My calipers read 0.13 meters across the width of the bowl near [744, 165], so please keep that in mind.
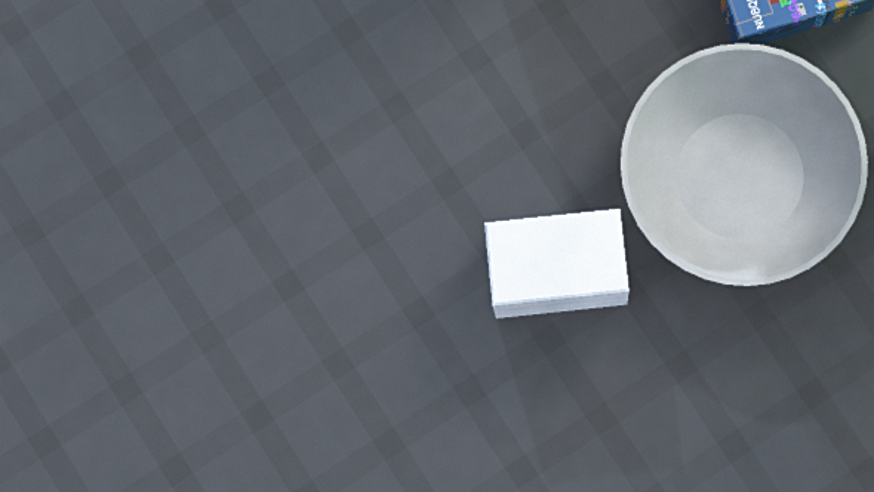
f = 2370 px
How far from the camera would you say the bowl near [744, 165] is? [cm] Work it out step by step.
True size ≈ 13.0 cm (given)
Endpoints: (658, 78), (830, 251)
Size in pixels = √((830 - 658)² + (251 - 78)²) = 244 px
Depth = focal length · true size / size in pixels = 2370 · 13.0 / 244 = 126.3 cm
